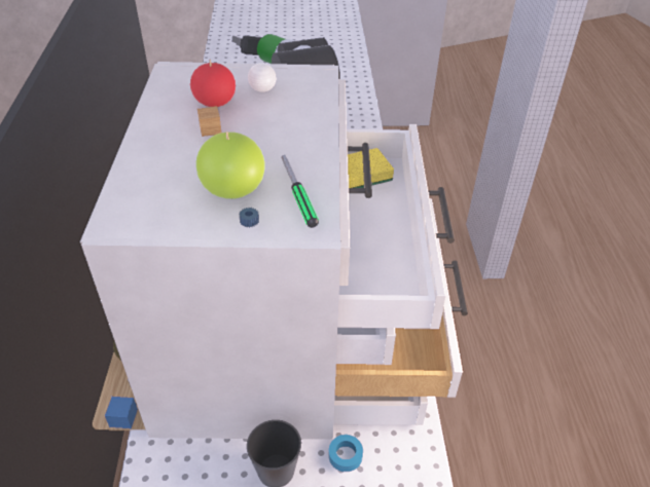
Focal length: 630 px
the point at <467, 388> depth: 215.8 centimetres
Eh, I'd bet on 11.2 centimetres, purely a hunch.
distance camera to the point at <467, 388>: 215.8 centimetres
